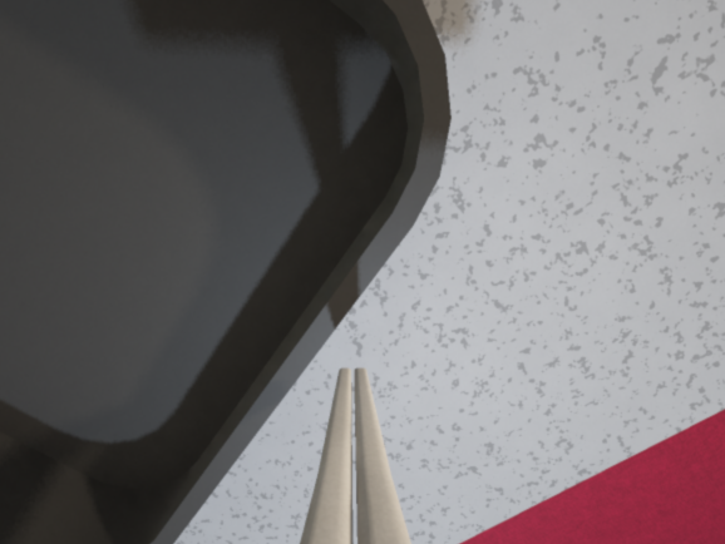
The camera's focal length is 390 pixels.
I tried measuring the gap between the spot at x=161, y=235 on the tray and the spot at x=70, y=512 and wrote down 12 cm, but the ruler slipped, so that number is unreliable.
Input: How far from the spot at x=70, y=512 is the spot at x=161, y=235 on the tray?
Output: Somewhere around 15.1 cm.
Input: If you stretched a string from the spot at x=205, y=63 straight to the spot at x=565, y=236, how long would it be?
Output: About 16.4 cm, straight-line.
